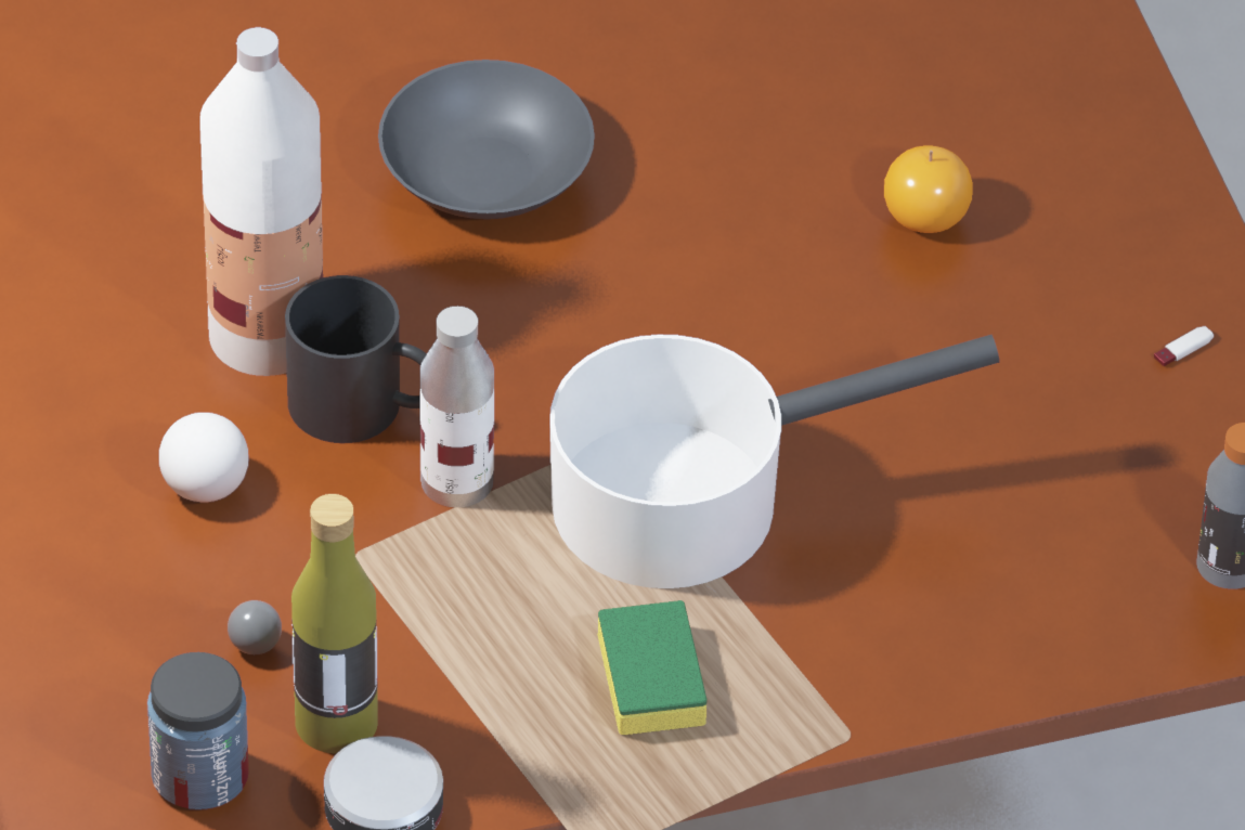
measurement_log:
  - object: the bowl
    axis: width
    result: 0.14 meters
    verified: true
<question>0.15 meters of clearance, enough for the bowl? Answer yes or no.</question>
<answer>Yes.</answer>
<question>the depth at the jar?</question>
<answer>The depth is 3.94 meters.</answer>
